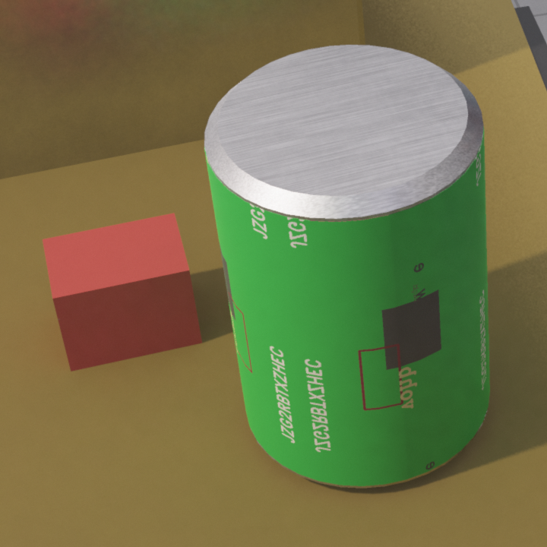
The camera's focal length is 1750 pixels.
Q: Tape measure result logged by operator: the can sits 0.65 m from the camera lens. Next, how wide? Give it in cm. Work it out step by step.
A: Depth ~ 65.0 cm (given)
Edges: (227, 286), (486, 245)
Size in pixels = sqrt((486 - 227)**2 + (286 - 245)**2) = 262 px
Actual size = depth * size in pixels / focal length = 65.0 * 262 / 1750 = 9.7 cm
